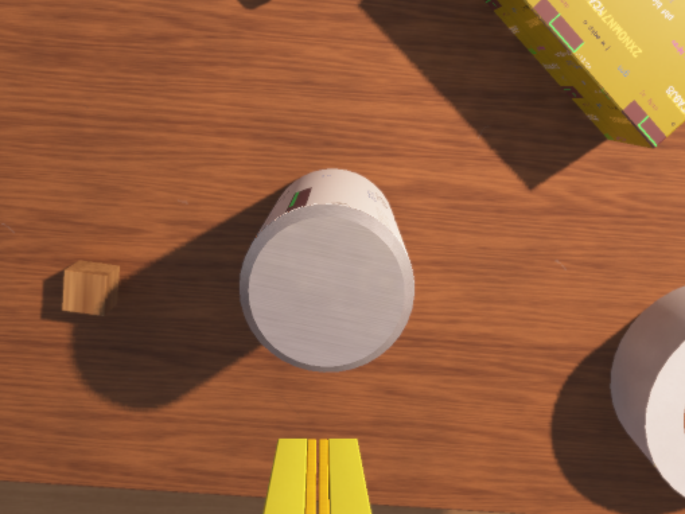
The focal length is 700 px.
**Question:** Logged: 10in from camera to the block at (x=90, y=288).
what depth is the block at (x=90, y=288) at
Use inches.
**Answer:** The camera is 10in from the block at (x=90, y=288).

